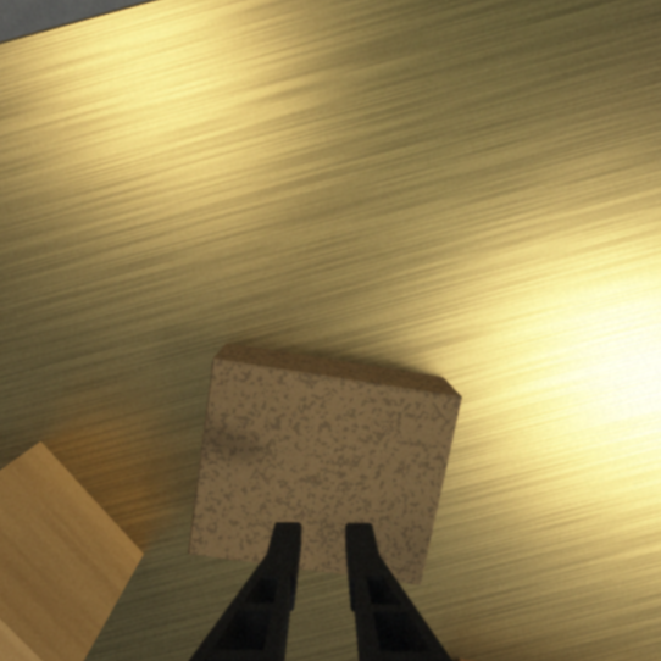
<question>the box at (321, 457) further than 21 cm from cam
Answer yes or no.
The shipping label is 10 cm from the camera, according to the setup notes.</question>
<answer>no</answer>
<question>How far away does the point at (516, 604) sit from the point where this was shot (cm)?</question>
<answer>22 cm</answer>
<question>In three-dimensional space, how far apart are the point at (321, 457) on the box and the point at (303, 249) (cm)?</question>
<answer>8 cm</answer>
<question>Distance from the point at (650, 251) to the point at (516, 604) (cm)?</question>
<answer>16 cm</answer>
